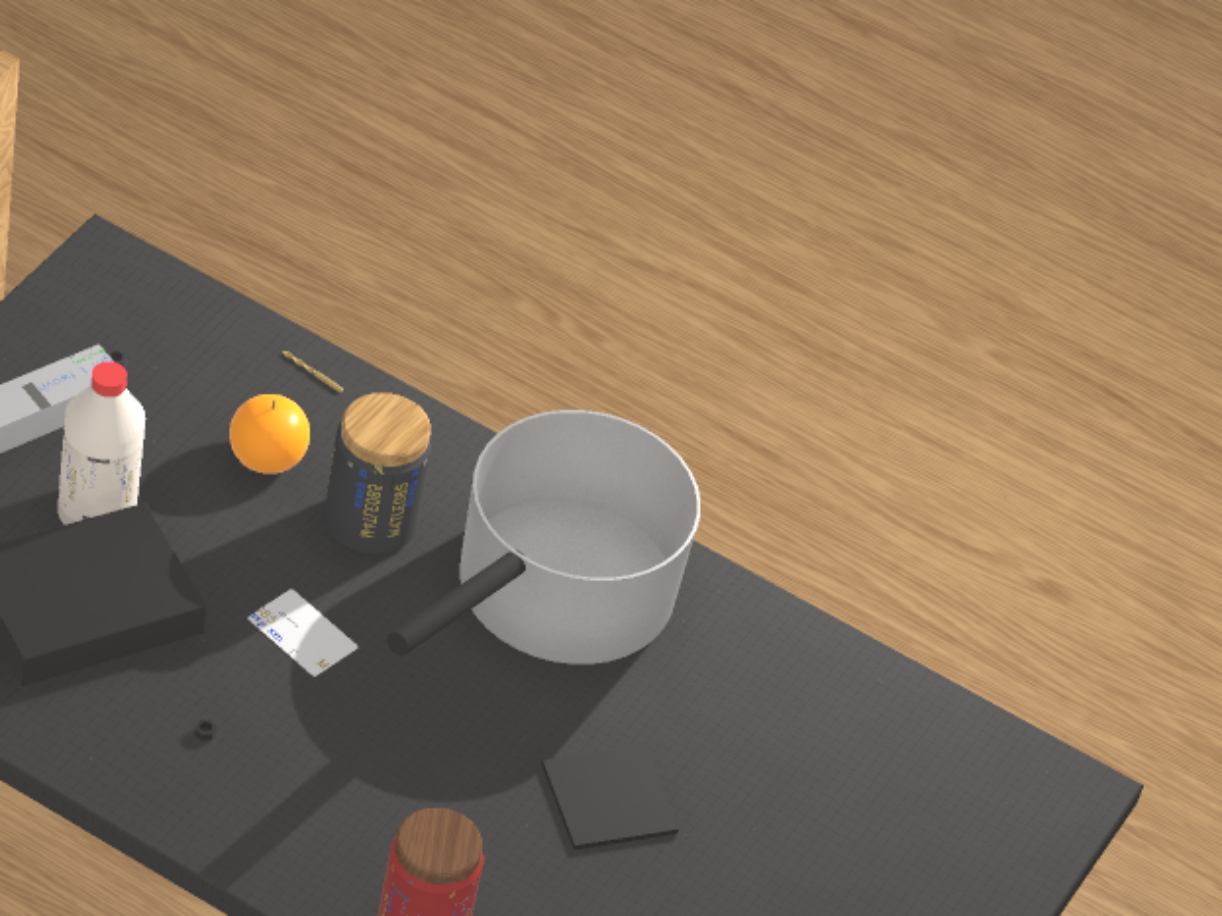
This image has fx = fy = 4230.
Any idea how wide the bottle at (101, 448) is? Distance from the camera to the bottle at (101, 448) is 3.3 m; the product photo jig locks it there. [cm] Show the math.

Distance = 330.0 cm (from the question)
Edge pixels: (63, 441), (141, 447)
Span in pixels = sqrt((141 - 63)^2 + (447 - 441)^2) = 78 px
Real span = distance * span in pixels / focal length = 330.0 * 78 / 4230 = 6.1 cm
